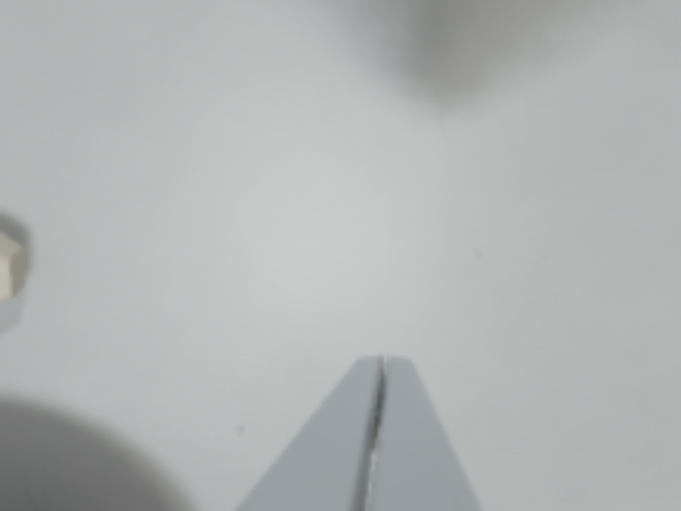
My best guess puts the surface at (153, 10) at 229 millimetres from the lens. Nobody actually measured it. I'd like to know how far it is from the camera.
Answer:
171 millimetres
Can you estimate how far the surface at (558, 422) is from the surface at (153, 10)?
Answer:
155 millimetres
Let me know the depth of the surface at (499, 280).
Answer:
198 millimetres
